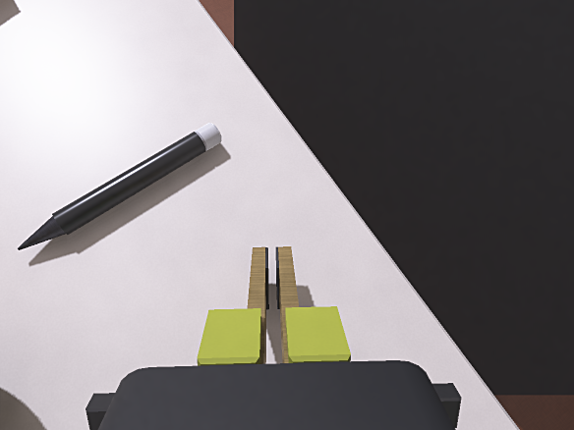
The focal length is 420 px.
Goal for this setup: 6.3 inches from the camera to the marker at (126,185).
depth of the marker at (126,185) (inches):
7.3
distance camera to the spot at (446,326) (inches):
33
